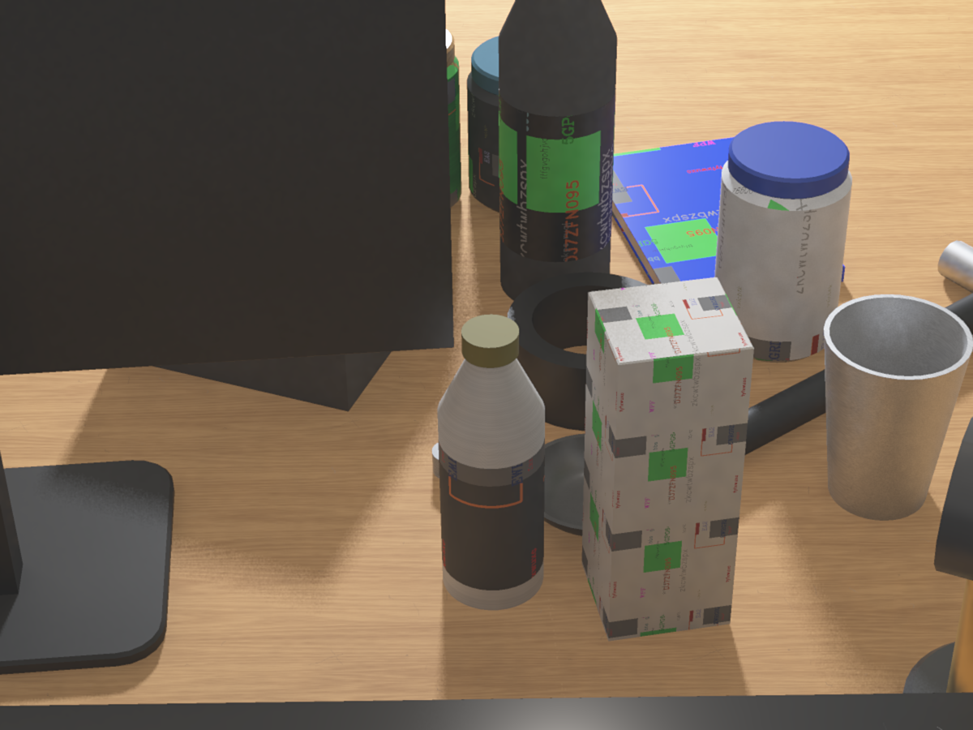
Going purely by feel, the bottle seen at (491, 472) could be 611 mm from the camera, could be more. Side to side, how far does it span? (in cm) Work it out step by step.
Depth ≈ 105.4 cm
Opposite edges: (439, 462), (544, 462)
Apparent size = 544 - 439 = 105 px
Focal length ≈ 1960 px
Real size = depth · apparent size / focal length = 105.4 · 105 / 1960 = 5.6 cm
